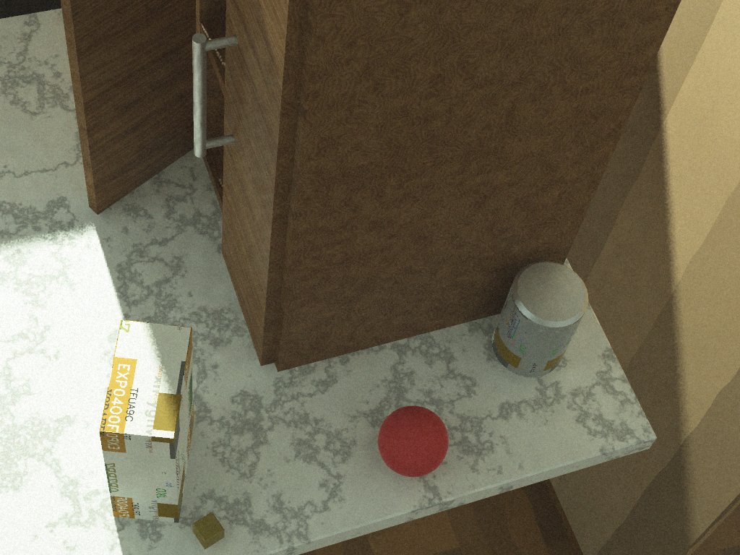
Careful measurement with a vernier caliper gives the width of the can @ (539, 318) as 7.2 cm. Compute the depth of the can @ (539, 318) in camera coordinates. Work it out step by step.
Physical size ≈ 7.2 cm (your figure)
Opposite edges: (503, 305), (574, 333)
Size in pixels = √((574 − 503)² + (333 − 305)²) = 76 px
Focal length ≈ 1250 px
Depth = focal length × physical size / size in pixels = 1250 × 7.2 / 76 = 118.4 cm
